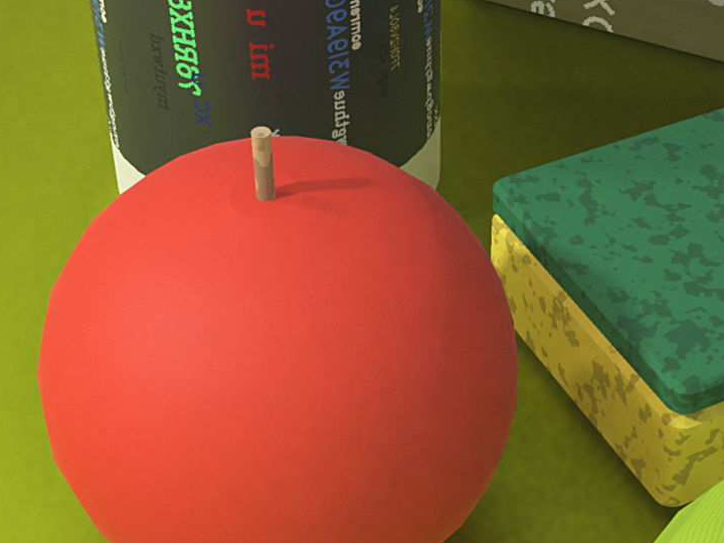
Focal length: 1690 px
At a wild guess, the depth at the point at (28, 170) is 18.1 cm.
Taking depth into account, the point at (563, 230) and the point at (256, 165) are 7.1 cm apart.
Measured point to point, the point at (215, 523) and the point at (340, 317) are 3.1 cm apart.
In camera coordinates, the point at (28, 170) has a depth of 33.5 cm.
